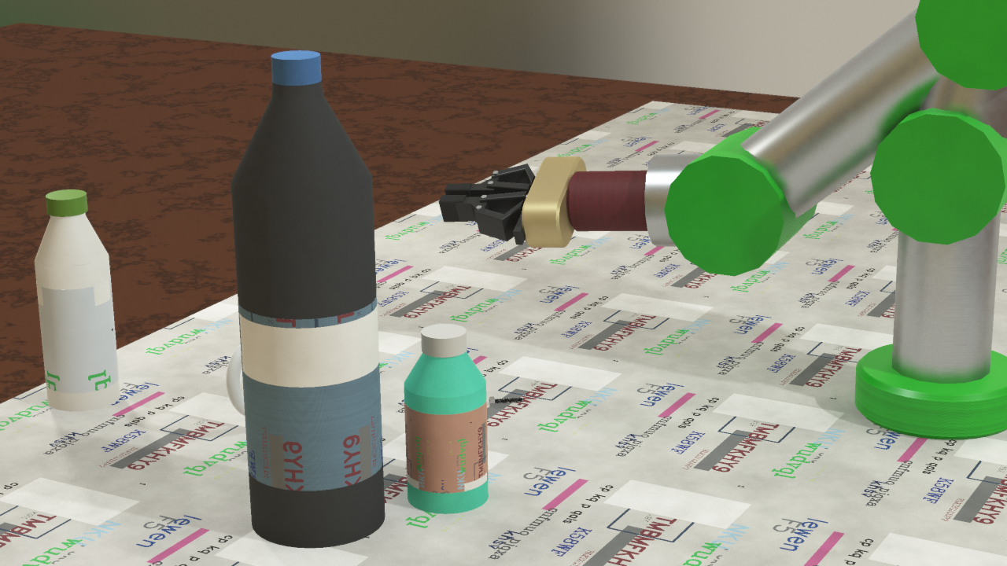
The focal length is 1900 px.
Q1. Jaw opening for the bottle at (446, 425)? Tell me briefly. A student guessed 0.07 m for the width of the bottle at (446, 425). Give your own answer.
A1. Somewhere near 0.05 m.

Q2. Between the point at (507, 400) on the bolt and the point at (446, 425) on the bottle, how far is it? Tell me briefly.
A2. About 0.21 m, straight-line.

